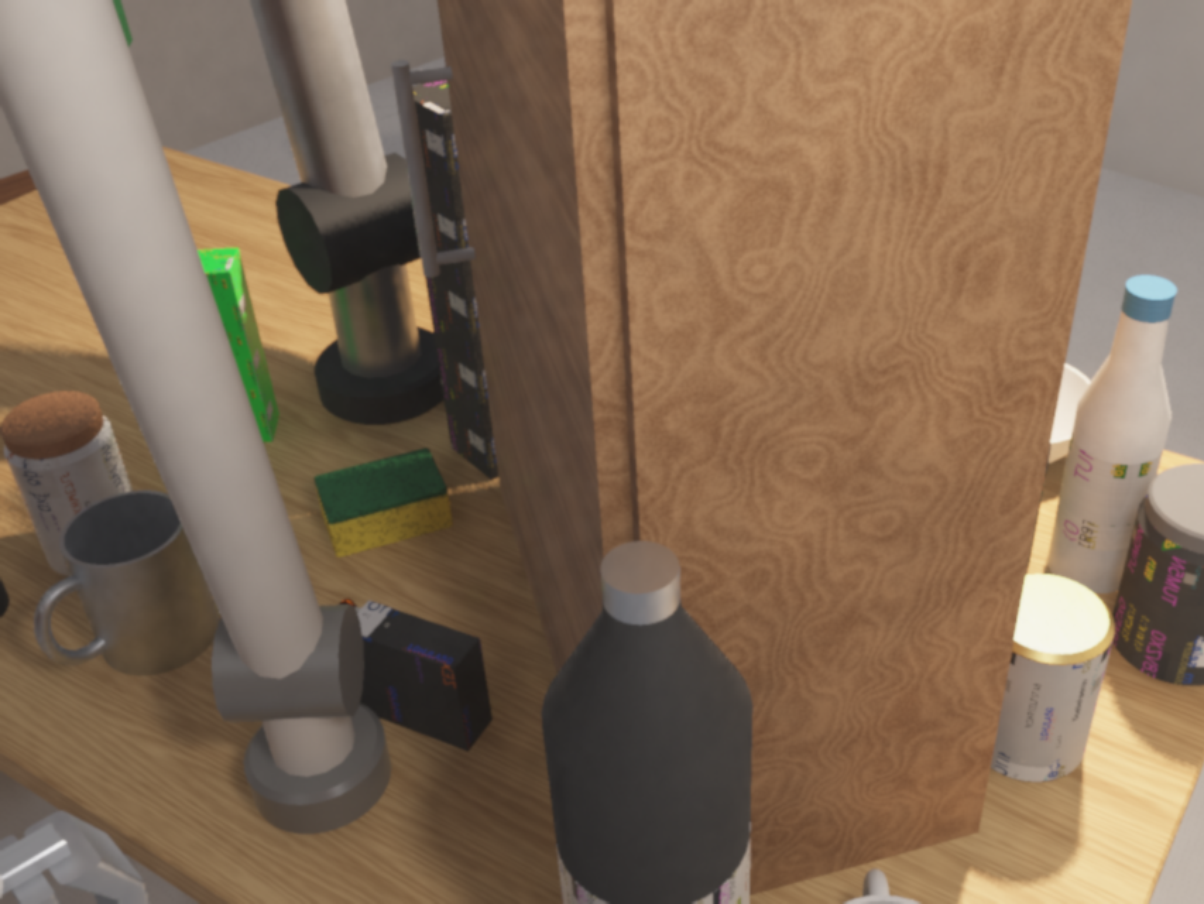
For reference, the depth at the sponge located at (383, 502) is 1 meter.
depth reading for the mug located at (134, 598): 0.87 meters
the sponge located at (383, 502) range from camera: 1 meter
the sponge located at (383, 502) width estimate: 0.09 meters
